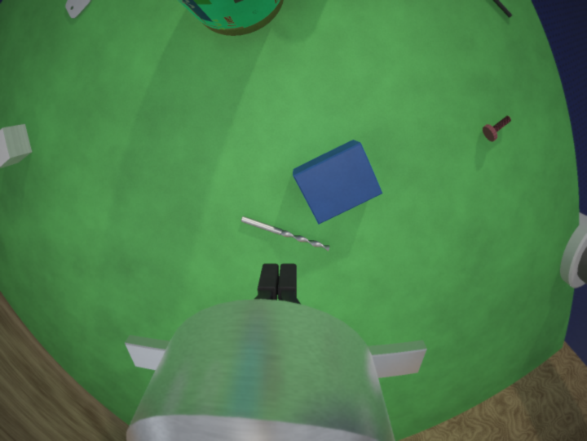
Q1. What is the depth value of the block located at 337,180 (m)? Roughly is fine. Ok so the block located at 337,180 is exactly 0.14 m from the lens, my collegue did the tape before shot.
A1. 0.14

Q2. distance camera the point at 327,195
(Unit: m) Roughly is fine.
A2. 0.14

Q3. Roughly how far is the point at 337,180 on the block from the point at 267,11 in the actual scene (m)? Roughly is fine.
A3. 0.09

